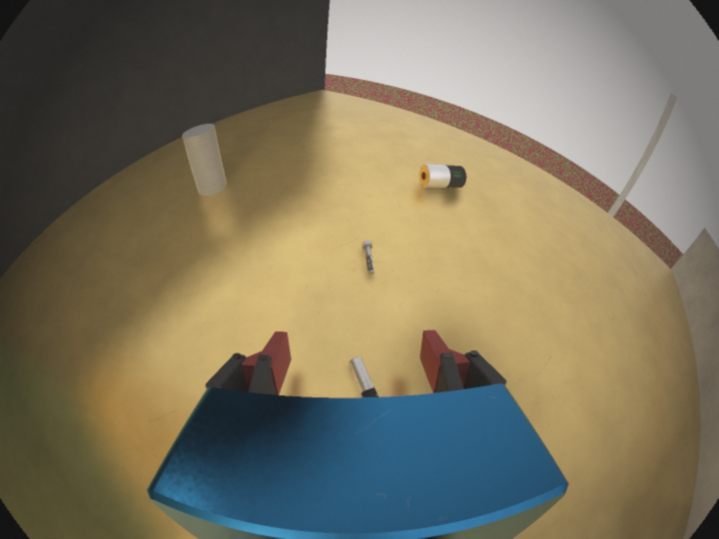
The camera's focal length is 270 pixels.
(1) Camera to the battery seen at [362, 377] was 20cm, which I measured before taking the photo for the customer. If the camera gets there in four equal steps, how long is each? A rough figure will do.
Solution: 5cm
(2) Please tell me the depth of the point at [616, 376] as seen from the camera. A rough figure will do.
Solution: 21cm
